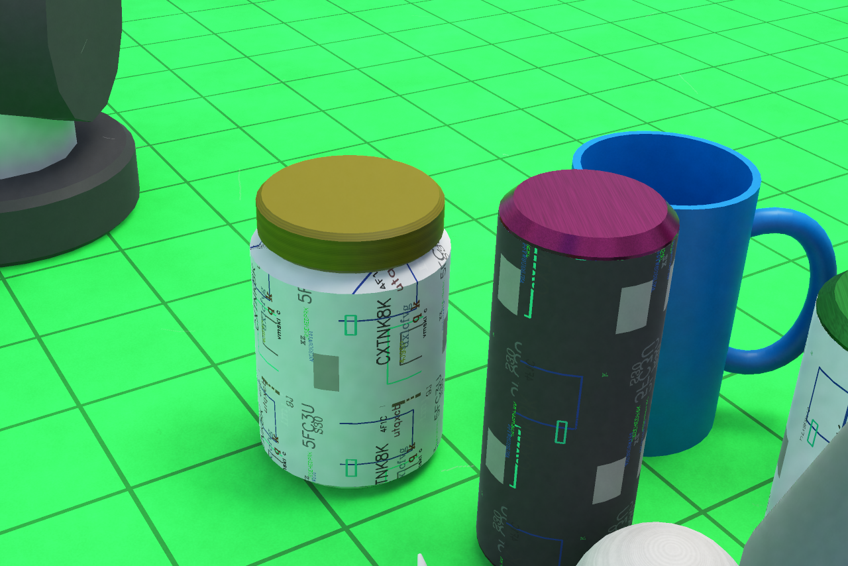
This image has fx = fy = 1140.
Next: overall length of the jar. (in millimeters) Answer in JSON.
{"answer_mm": 121}
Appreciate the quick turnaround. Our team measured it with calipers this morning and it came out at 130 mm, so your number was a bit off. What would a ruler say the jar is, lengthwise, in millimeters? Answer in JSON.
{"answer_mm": 130}
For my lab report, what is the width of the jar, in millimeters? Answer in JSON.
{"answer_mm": 73}
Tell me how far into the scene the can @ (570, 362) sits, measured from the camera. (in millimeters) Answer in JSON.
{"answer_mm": 356}
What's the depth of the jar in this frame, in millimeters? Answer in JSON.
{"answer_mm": 407}
